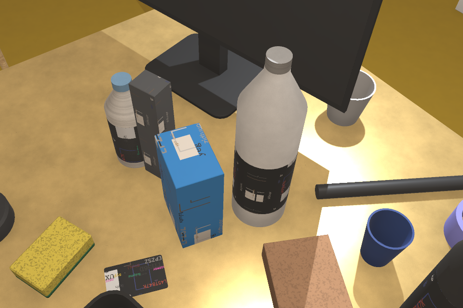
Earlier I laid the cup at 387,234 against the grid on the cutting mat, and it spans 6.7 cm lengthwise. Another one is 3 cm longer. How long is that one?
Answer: 9.7 cm
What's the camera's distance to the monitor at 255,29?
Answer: ~58.7 cm
